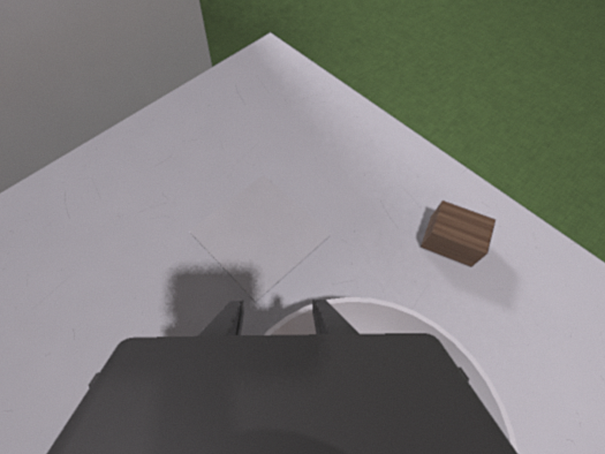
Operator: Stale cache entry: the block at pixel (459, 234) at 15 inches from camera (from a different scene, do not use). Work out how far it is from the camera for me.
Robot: around 11.2 inches
